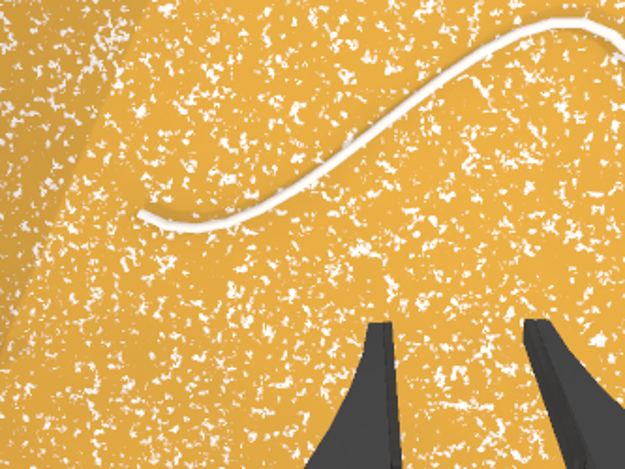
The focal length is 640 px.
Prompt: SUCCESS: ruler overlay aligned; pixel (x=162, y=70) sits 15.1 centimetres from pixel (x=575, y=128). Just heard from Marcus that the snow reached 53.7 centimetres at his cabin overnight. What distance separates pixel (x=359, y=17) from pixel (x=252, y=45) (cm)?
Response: Roughly 4 centimetres.

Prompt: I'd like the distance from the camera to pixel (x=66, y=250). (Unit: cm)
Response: Roughly 26.1 centimetres.

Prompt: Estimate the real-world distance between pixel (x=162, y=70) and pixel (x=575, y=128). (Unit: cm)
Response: 15.1 centimetres.

